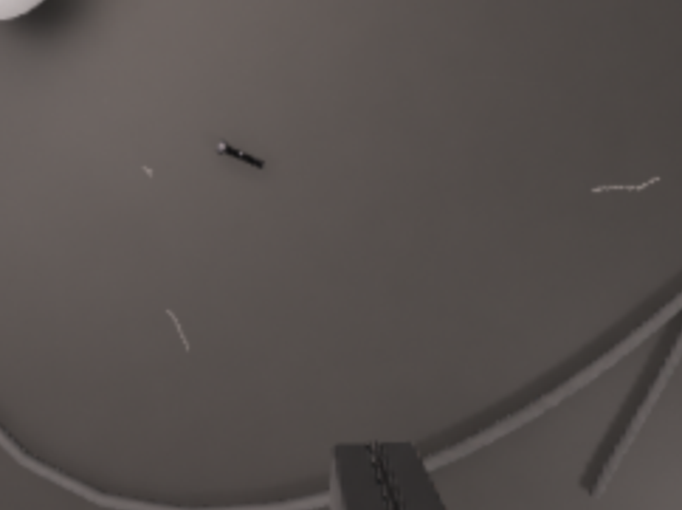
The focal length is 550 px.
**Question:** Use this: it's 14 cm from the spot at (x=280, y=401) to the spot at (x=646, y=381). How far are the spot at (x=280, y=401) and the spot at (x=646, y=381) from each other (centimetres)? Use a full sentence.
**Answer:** The Euclidean distance from the spot at (x=280, y=401) to the spot at (x=646, y=381) measures 14 cm.

